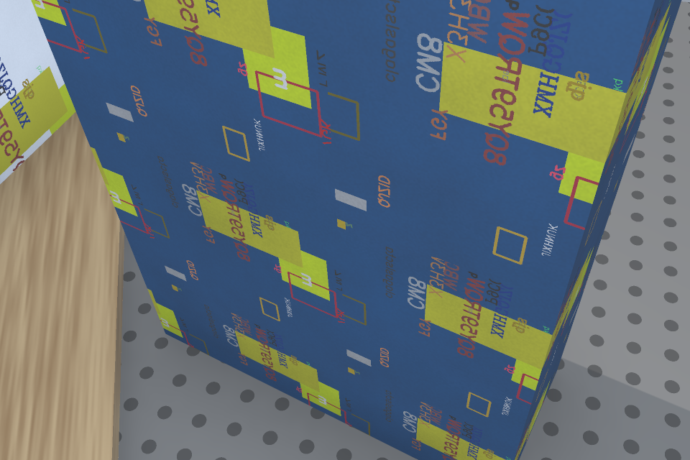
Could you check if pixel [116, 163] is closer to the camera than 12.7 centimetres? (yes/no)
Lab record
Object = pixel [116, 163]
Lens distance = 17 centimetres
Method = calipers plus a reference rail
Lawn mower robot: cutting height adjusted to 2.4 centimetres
No.

